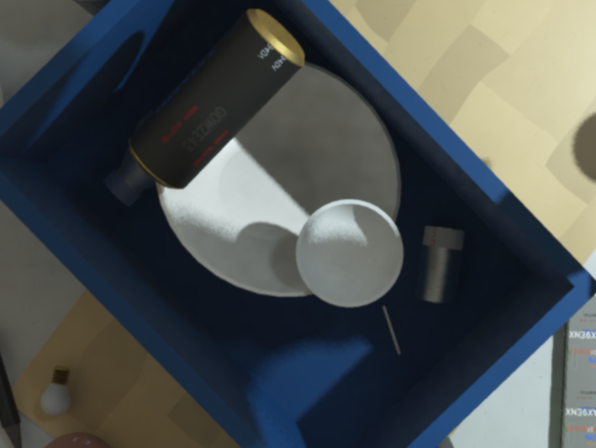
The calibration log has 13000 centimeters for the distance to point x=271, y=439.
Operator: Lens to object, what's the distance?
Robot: That 13000 centimeters doesn't fit this picture. I'd estimate 81.4 centimeters.
